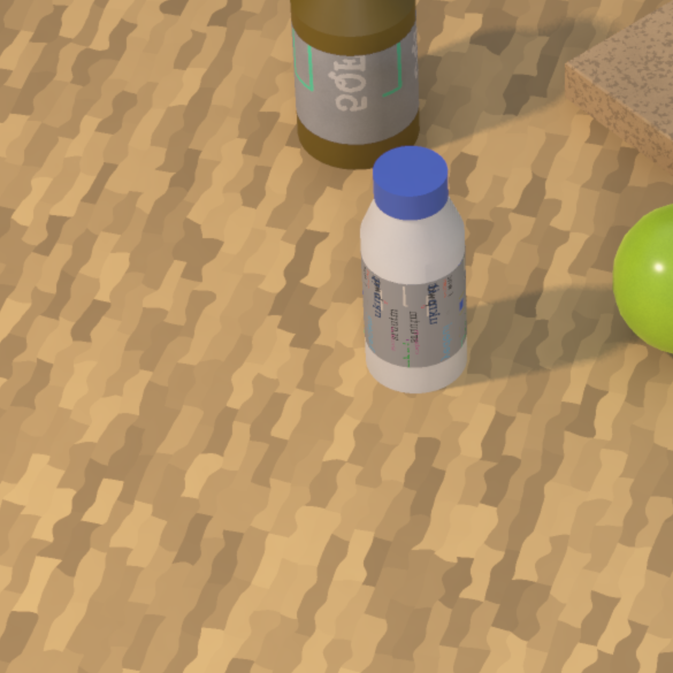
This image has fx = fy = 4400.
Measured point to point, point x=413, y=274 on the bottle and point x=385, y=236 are 2 centimetres apart.
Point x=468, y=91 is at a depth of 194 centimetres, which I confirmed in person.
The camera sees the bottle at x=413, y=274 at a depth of 176 centimetres.
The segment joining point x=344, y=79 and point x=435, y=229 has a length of 14 centimetres.
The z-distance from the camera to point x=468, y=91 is 194 centimetres.
